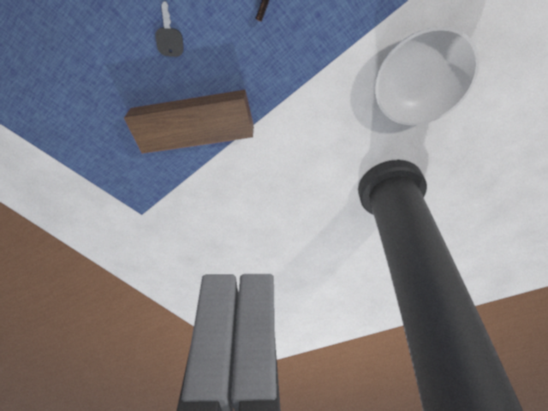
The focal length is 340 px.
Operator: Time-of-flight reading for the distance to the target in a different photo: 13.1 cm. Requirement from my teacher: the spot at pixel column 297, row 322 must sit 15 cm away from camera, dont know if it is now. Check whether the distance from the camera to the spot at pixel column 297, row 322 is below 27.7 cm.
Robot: No
